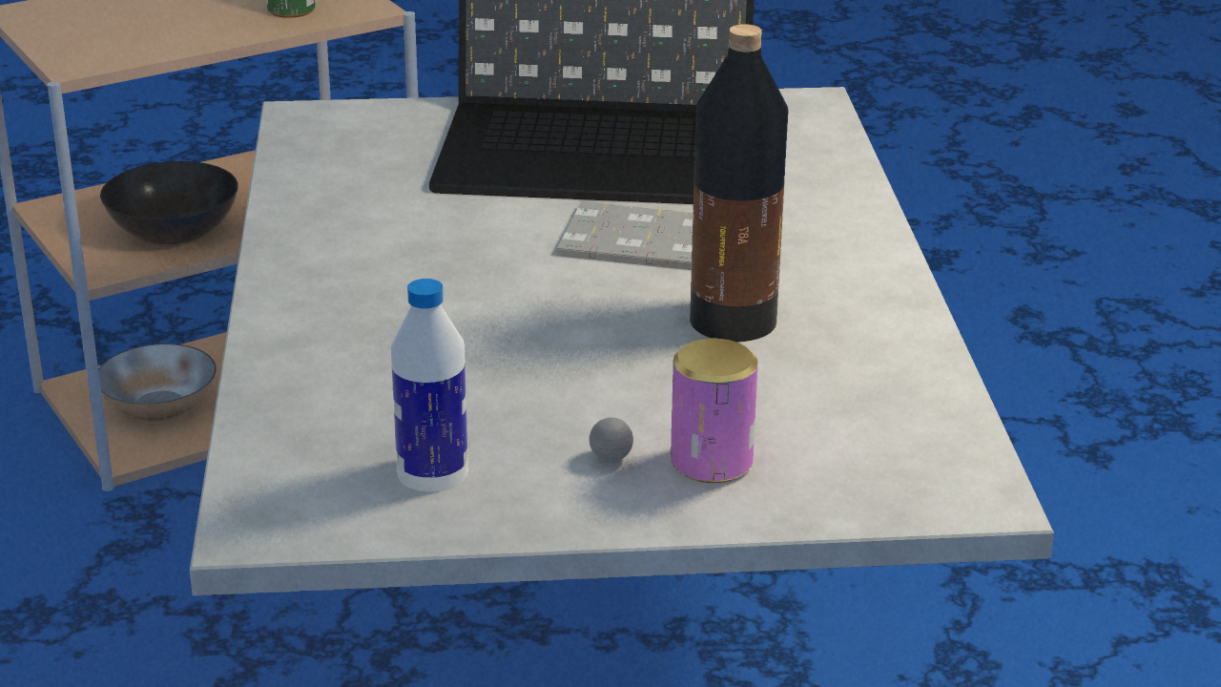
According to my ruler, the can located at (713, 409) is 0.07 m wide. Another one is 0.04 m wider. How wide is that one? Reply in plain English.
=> Going by the figure you gave, it's 0.11 m.
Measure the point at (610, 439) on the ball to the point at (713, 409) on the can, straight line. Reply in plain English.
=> I get 0.1 m.
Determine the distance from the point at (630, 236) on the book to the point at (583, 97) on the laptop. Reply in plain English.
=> It comes to 0.34 m.
